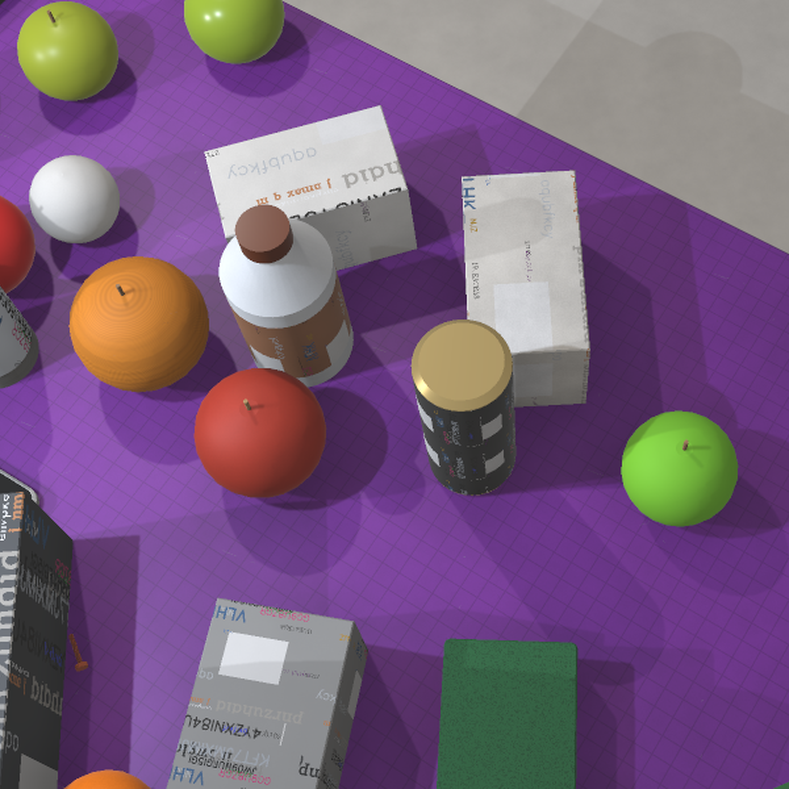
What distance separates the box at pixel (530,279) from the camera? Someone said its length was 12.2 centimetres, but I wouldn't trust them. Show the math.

Physical size ≈ 14.0 cm
Endpoints: (518, 174), (533, 405)
Size in the image = sqrt((533 - 518)^2 + (405 - 174)^2) = 231 px
Focal length ≈ 1350 px
Depth = focal length * physical size / size in the image = 1350 * 14.0 / 231 = 81.8 cm
